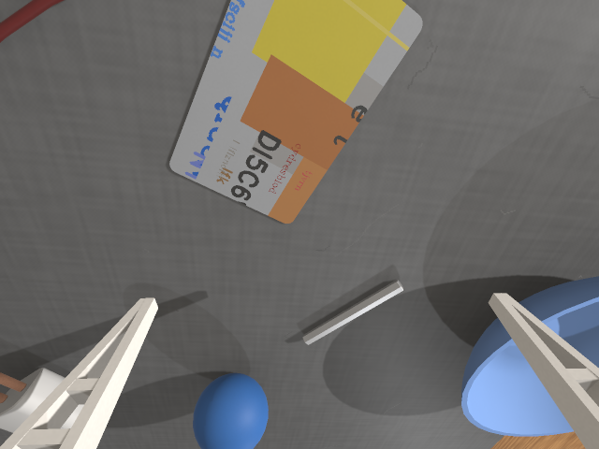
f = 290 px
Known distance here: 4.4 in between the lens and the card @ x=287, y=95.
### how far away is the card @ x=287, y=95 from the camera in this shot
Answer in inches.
4.4 in

